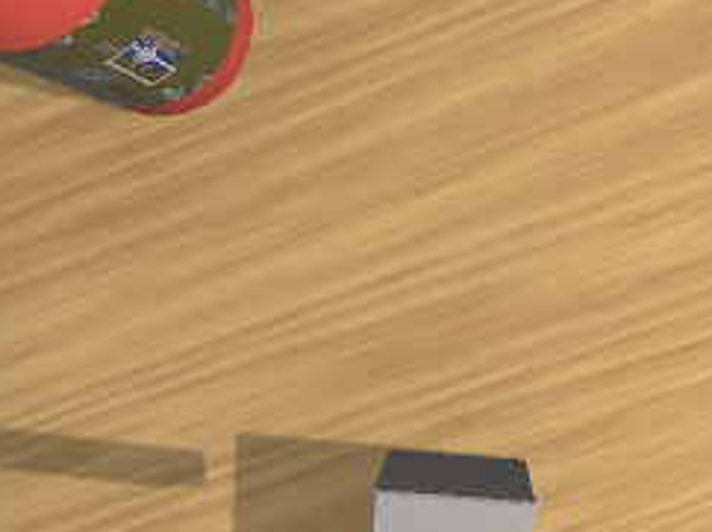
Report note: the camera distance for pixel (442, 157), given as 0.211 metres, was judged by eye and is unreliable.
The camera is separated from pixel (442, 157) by 0.24 metres.
